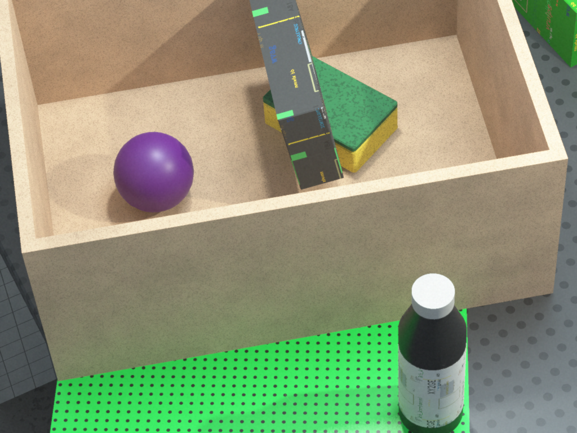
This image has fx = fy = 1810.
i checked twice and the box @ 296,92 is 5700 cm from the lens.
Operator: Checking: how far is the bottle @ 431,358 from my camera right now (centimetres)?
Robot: 129 cm
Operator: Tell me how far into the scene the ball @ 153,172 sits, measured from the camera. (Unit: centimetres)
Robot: 147 cm
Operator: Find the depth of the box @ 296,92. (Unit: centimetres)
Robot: I think there's been a mix-up: it looks like 143 cm, not 5700 cm.
